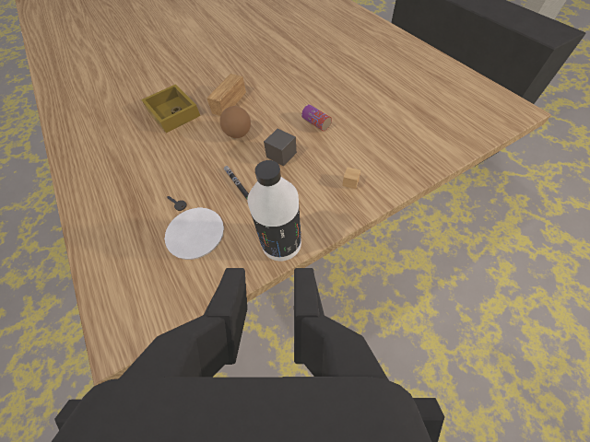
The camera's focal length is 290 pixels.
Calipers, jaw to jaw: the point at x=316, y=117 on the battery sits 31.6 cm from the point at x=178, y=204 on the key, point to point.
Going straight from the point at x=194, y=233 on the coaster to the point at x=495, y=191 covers 143 cm.
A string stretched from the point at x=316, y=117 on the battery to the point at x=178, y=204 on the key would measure 31.6 cm.
